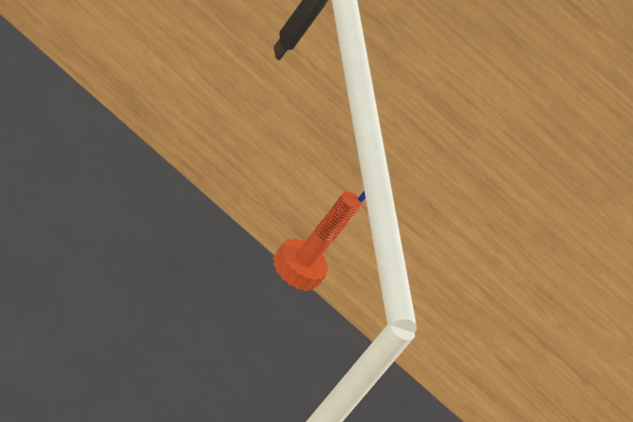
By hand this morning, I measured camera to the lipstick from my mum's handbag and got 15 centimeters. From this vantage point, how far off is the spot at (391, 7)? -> 317.4 centimeters
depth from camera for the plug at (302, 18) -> 96.9 centimeters
